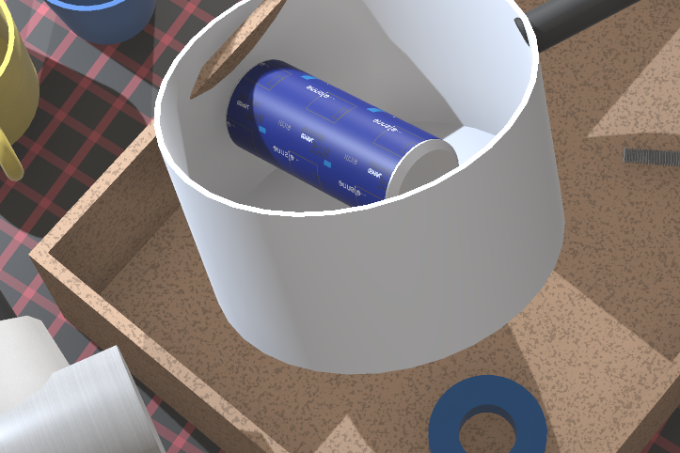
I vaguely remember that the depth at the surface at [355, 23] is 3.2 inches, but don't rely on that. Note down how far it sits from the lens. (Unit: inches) Around 50.6 inches.
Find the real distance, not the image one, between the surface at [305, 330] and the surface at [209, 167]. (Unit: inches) Around 5.2 inches.
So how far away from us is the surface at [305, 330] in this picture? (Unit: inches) Around 46.6 inches.
